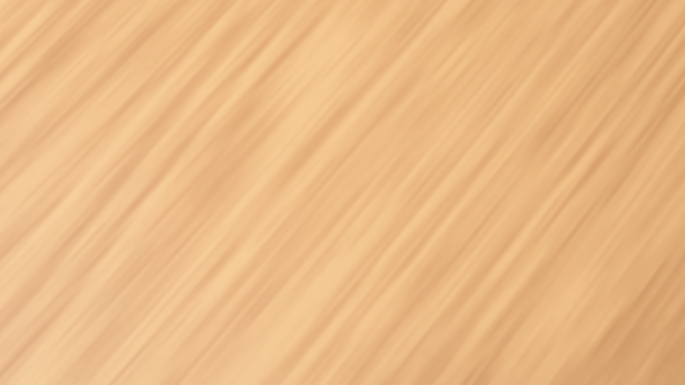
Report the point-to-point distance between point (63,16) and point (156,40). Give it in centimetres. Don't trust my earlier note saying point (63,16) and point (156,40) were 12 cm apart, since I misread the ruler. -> 3.6 cm
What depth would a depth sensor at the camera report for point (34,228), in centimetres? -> 26.7 cm
